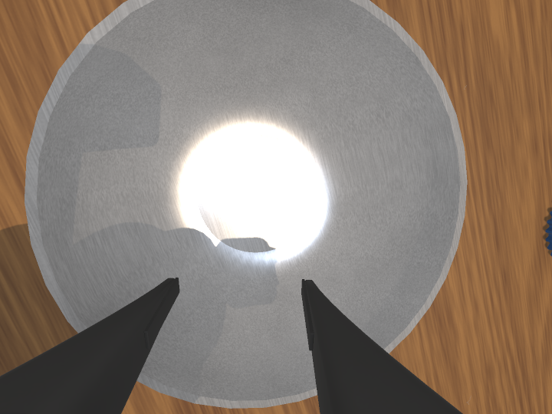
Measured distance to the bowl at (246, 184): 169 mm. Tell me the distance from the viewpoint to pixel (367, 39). 126 mm
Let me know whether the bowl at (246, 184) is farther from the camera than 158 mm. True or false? True
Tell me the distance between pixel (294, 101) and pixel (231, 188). 59 mm
